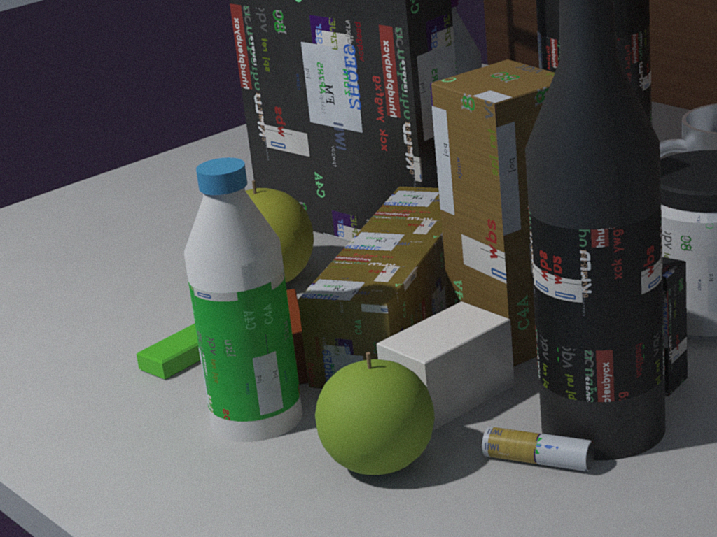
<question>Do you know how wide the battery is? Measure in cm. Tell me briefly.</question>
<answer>1.8 centimeters</answer>
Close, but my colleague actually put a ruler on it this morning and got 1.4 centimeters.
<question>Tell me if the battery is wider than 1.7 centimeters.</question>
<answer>Nope.</answer>
